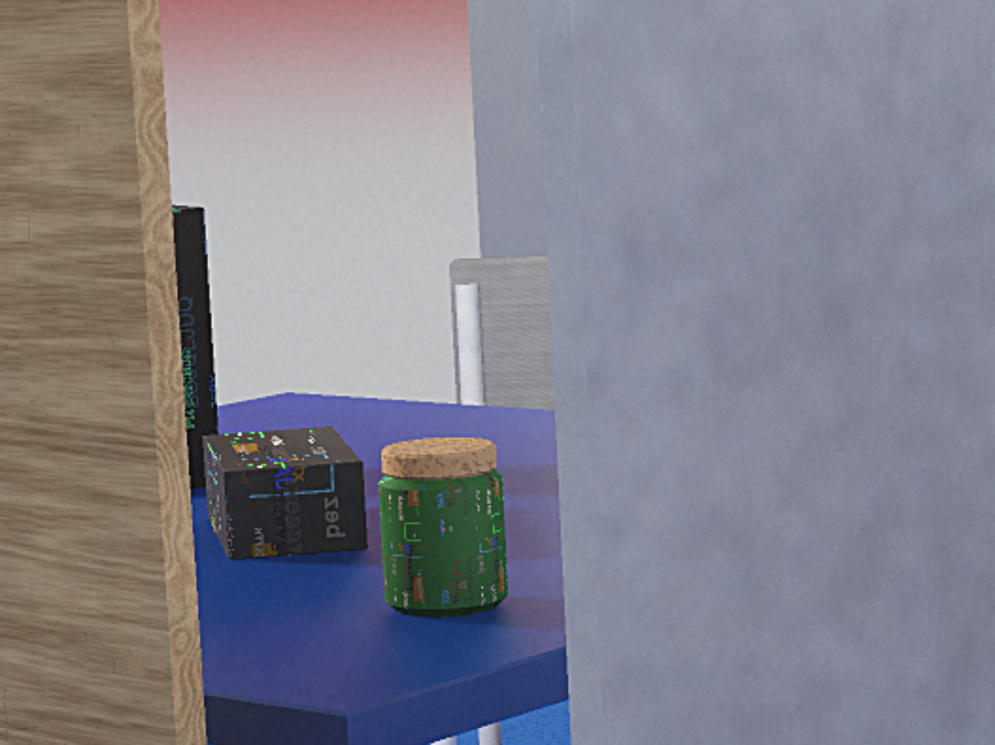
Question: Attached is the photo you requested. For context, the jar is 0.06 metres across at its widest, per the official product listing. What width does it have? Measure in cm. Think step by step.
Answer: Physical size ~ 6.0 cm (from the question)
So the width is 6.0 cm.
